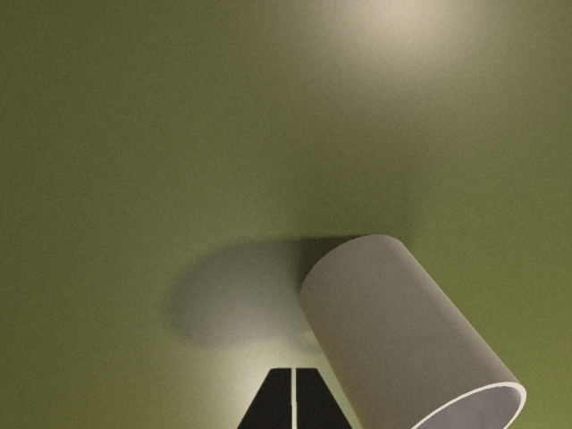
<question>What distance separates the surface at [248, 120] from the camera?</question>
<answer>0.222 metres.</answer>
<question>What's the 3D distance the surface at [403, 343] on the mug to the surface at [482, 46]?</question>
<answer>0.153 metres.</answer>
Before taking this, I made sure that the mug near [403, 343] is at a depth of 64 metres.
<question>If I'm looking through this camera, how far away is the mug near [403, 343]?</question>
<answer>64 metres can't be right. It looks like about 0.238 metres.</answer>
